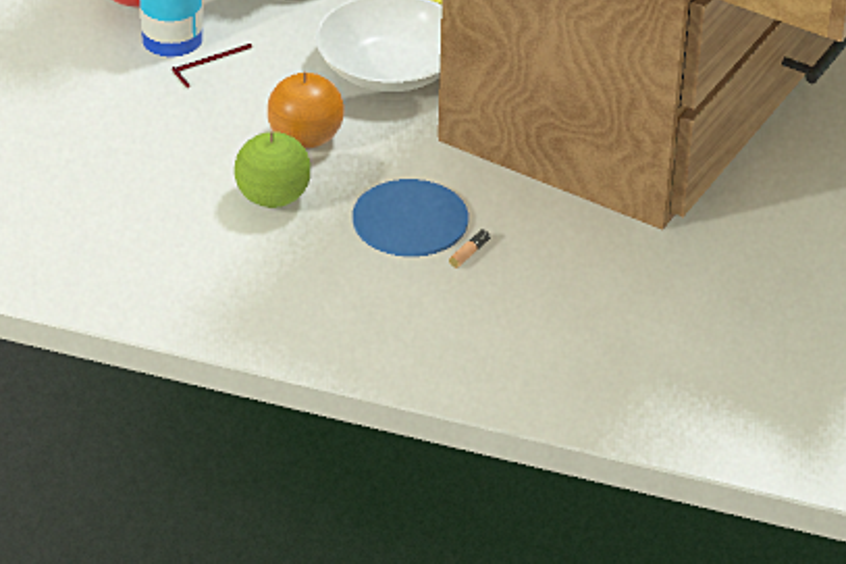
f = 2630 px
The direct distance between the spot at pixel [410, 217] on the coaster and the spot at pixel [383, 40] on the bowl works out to 0.25 m.
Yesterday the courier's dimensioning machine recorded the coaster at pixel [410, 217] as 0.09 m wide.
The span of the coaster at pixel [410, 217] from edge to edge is 0.09 m.
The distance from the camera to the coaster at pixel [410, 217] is 2.11 m.
